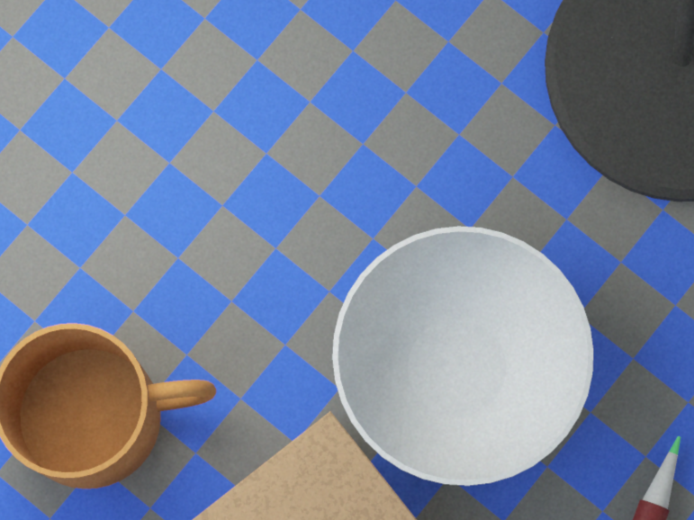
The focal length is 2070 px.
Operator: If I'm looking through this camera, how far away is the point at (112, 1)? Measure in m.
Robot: 1.3 m
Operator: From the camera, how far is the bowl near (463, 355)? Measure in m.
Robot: 1.25 m
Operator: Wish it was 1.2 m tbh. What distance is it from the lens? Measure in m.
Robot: 1.25 m
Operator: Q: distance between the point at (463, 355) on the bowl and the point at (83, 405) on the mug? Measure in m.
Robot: 0.23 m
